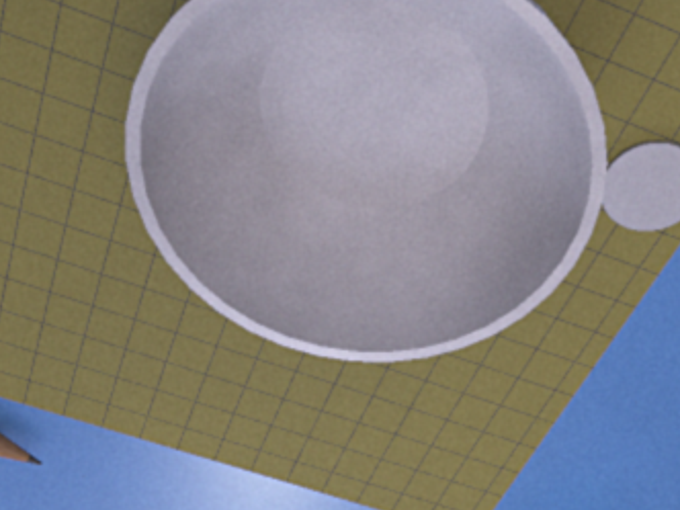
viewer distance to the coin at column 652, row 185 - 26.3cm
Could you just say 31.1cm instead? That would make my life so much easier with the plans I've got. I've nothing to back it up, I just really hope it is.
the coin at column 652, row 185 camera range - 26.3cm
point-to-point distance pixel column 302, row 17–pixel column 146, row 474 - 17.1cm
